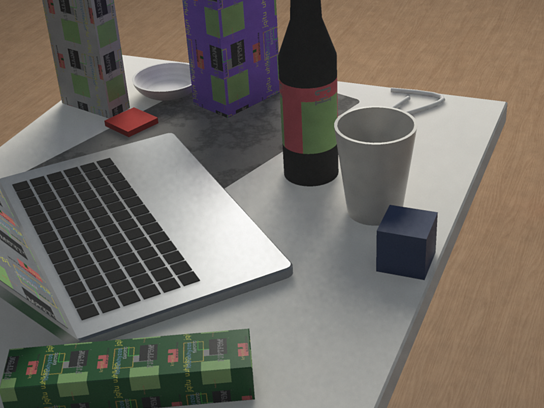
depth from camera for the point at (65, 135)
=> 43.7 in
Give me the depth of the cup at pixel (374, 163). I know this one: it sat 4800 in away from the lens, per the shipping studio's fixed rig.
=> About 33.9 in, going by the photo. Is 4800 in a typo?
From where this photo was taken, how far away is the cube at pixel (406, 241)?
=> 32.2 in
